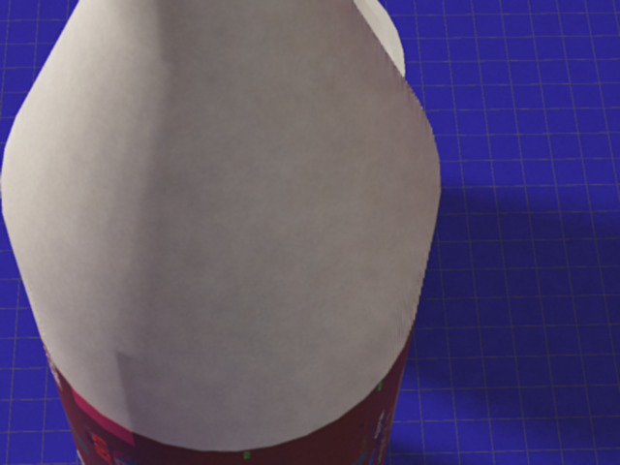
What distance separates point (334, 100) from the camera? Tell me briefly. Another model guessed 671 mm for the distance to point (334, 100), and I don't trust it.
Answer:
Around 202 mm.
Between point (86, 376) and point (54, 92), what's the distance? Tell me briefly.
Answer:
About 57 mm apart.
